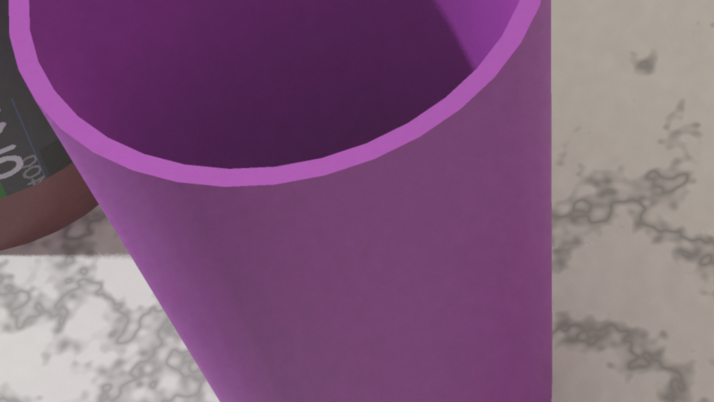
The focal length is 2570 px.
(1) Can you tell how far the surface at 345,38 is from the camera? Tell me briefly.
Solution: About 423 mm.
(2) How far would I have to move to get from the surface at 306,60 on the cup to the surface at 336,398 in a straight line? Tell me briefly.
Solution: 63 mm
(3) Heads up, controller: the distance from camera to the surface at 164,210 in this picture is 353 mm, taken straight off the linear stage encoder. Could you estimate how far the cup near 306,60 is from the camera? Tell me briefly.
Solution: 426 mm from the camera.
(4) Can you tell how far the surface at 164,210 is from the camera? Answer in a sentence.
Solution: The stated value is 353 mm.
